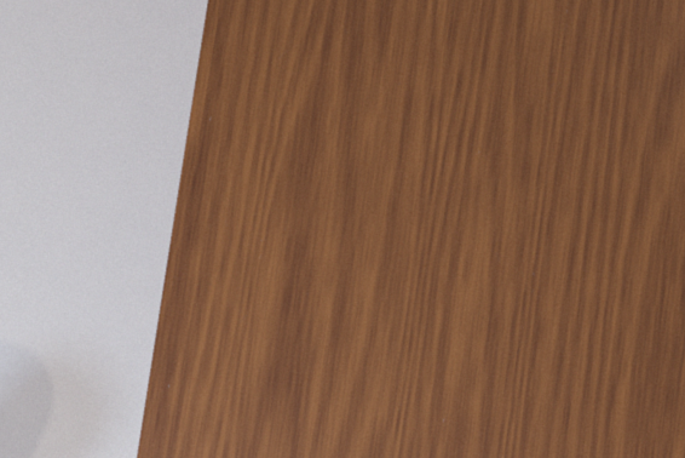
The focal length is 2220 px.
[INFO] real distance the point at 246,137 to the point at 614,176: 11 cm.
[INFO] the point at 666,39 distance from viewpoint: 69 cm.
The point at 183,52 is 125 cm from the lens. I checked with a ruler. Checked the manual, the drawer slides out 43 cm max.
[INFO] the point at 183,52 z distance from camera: 125 cm.
